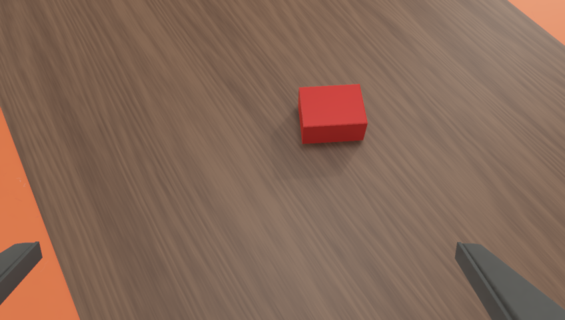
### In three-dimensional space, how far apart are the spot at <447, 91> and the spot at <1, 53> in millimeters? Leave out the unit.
358

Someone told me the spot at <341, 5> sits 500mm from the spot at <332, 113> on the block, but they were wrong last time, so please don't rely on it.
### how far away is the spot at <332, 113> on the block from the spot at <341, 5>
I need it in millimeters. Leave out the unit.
138

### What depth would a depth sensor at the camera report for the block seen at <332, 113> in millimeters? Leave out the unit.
323

